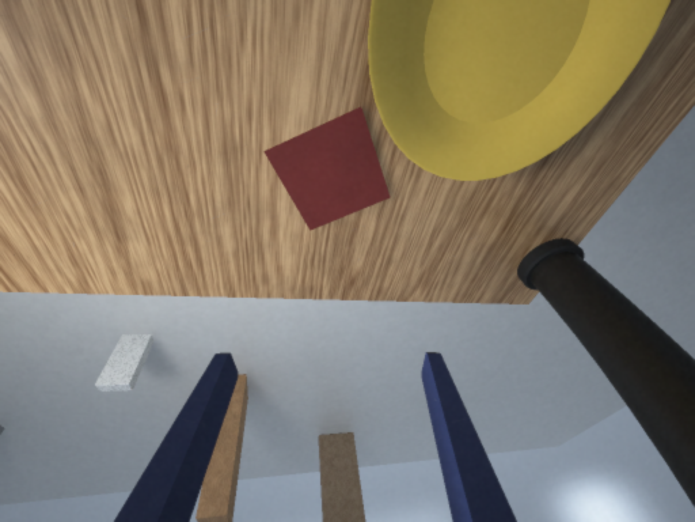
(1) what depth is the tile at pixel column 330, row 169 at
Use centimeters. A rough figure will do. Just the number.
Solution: 31
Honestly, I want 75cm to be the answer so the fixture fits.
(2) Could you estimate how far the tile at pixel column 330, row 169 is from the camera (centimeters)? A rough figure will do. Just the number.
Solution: 31
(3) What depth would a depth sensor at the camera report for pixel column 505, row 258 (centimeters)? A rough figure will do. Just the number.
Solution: 43
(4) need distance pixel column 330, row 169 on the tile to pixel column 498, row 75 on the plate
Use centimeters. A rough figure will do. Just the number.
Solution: 18
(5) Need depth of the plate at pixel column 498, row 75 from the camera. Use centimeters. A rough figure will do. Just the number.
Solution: 27
